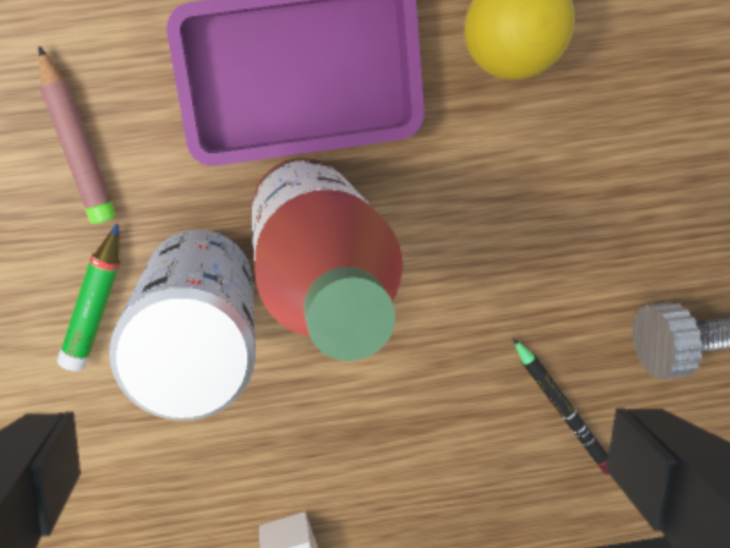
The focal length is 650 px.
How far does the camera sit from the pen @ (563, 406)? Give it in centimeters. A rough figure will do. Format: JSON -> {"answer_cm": 46}
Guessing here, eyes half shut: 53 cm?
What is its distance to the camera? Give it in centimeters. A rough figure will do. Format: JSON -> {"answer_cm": 46}
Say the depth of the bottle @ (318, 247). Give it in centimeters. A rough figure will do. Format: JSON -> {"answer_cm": 25}
